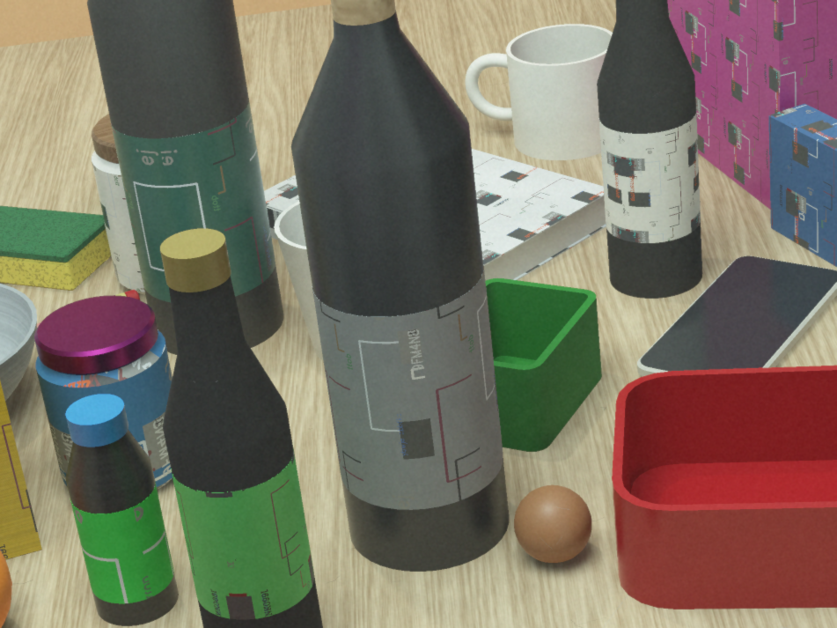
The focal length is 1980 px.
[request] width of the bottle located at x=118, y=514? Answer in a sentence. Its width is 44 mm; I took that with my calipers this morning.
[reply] That's given as 44 mm.
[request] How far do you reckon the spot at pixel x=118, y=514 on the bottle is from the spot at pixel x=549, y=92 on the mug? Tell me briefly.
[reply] Straight line: 590 mm.
